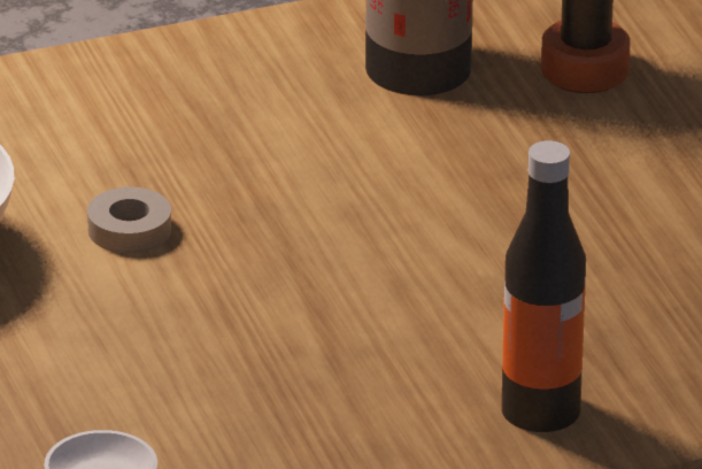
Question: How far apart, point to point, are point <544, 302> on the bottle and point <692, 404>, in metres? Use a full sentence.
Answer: The 3D distance between point <544, 302> on the bottle and point <692, 404> comes to 0.17 metres.

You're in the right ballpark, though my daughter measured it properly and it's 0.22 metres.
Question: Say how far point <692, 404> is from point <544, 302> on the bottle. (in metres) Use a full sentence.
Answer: The distance from point <544, 302> on the bottle to point <692, 404> is 0.22 metres.

